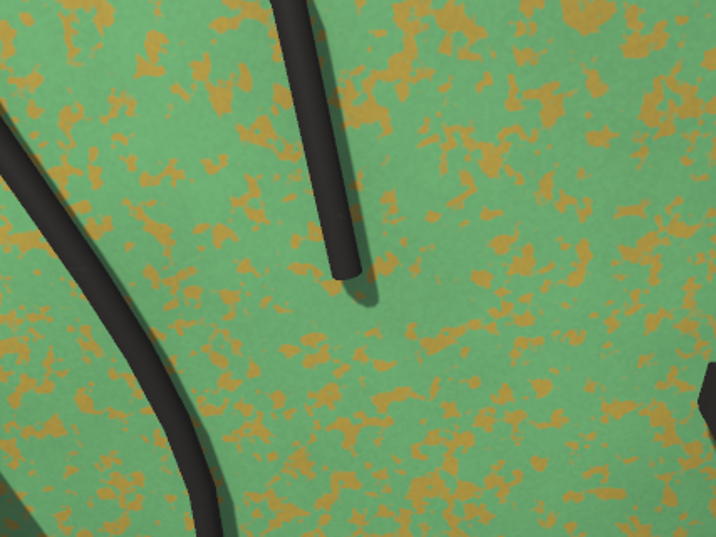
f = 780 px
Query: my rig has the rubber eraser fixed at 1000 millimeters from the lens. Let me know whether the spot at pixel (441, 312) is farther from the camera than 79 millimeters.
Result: Yes
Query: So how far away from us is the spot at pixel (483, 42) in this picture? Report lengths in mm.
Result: 88 millimeters
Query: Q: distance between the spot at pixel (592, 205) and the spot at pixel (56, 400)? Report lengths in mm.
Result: 75 millimeters
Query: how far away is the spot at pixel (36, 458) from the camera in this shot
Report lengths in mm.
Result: 109 millimeters
